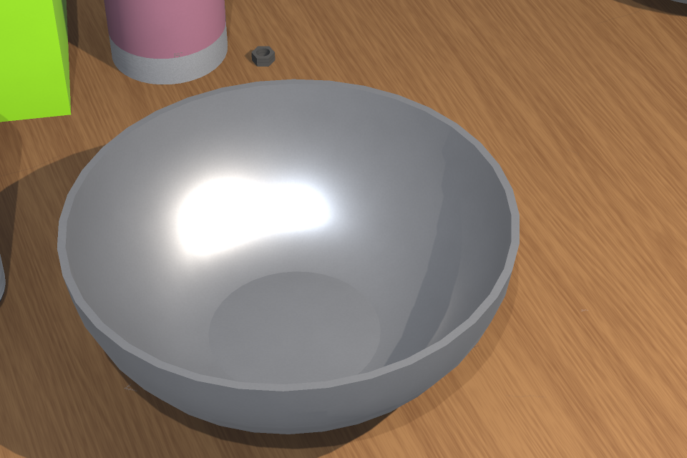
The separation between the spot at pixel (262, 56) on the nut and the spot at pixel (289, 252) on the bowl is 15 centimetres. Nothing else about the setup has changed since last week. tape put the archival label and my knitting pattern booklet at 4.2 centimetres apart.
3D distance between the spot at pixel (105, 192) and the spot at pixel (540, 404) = 19 centimetres.
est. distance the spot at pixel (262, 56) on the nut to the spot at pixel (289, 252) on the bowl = 15 centimetres.
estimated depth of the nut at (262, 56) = 78 centimetres.
